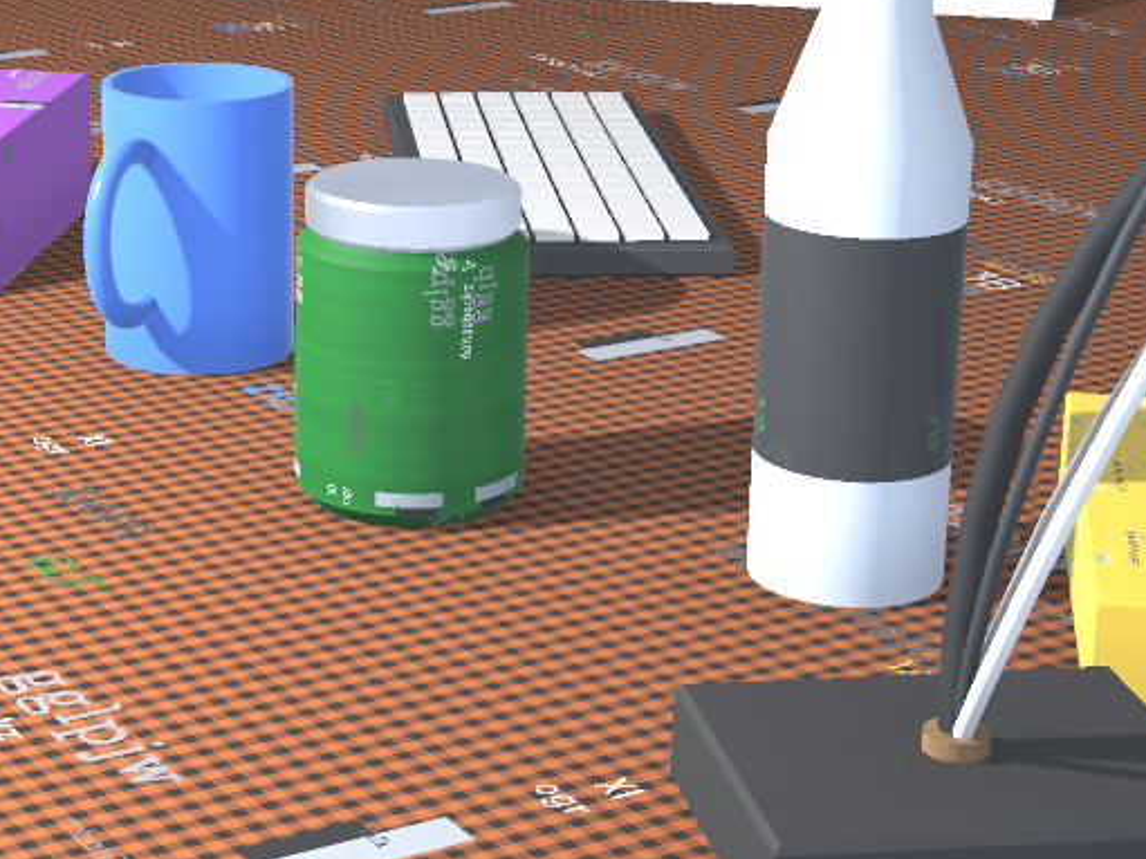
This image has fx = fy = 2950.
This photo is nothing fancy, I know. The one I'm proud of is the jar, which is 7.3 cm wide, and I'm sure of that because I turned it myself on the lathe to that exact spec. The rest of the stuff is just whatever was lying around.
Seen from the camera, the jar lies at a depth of 92.6 cm.
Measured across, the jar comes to 7.3 cm.
